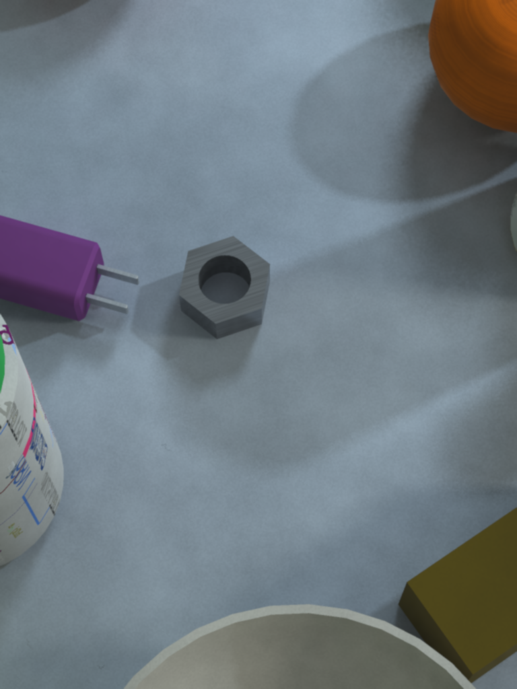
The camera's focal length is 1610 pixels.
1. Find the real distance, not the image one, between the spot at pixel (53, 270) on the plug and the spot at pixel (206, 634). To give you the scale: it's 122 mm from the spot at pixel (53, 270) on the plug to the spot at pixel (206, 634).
122 mm
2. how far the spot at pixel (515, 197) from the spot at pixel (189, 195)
101 mm
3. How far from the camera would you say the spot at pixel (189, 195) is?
505 mm
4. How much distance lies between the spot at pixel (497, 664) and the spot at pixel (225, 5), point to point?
230 mm
